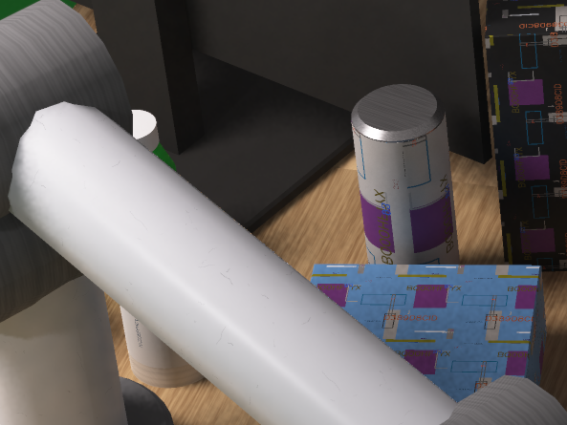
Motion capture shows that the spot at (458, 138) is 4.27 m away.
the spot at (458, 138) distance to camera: 4.27 m
